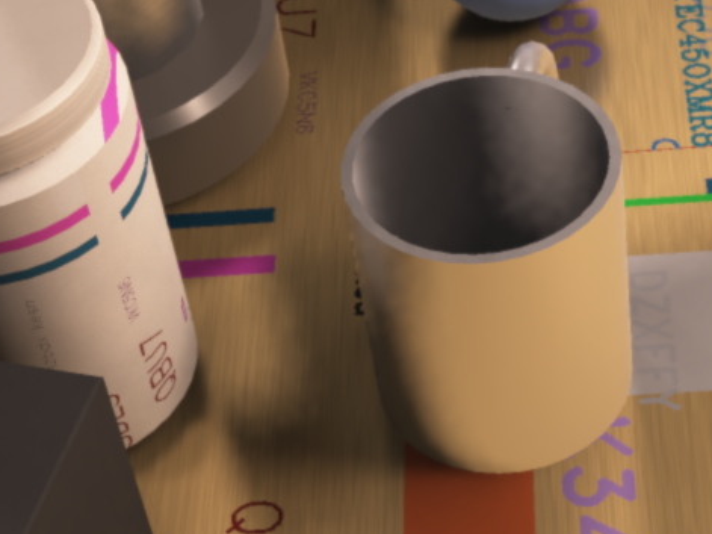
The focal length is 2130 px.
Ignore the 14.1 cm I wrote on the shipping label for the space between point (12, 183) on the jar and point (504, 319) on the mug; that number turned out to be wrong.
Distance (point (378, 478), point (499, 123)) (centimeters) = 9.9
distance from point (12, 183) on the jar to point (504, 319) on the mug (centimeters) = 12.2
